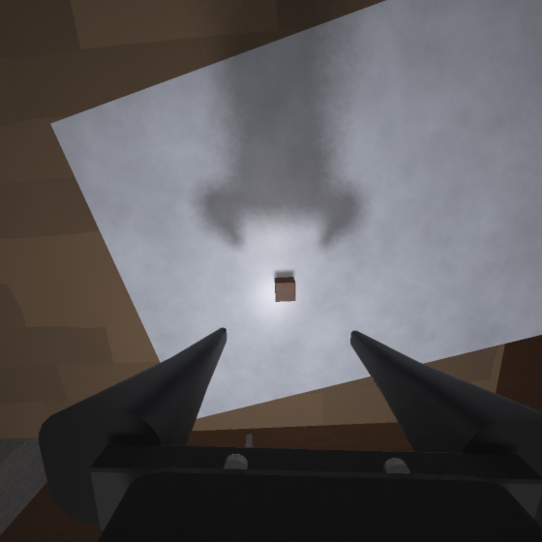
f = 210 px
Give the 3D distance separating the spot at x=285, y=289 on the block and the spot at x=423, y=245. 6 inches
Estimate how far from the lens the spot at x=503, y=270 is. 8.7 inches
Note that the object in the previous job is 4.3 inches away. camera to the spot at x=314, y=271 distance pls 8.8 inches
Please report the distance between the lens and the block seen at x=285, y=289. 8.2 inches
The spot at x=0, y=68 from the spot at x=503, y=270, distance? 20.9 inches
